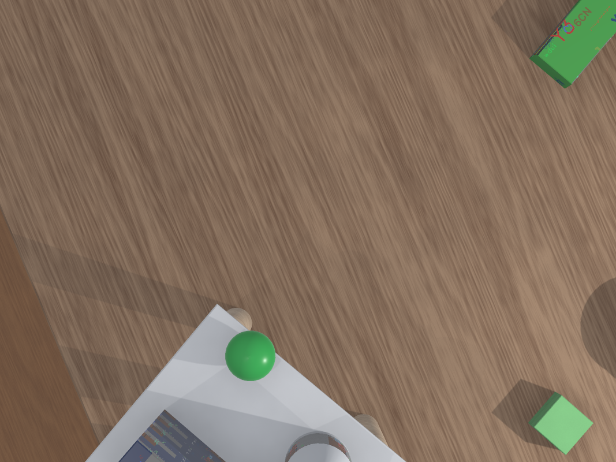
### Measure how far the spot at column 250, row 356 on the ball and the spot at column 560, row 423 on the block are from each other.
About 40.7 cm.

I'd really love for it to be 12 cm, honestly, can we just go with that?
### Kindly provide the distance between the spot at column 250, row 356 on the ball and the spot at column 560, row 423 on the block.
About 40.7 cm.

